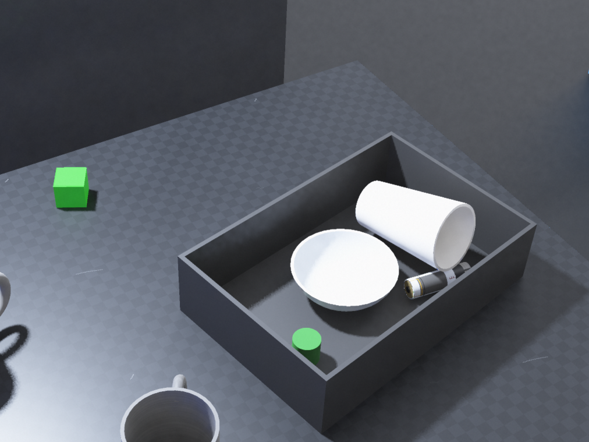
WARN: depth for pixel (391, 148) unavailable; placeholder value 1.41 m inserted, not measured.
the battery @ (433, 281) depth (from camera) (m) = 1.03
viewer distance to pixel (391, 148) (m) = 1.13
